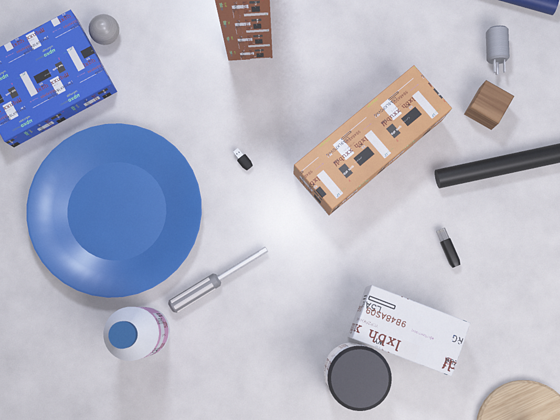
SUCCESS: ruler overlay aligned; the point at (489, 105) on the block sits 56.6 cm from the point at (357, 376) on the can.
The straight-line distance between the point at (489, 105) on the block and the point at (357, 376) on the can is 56.6 cm.
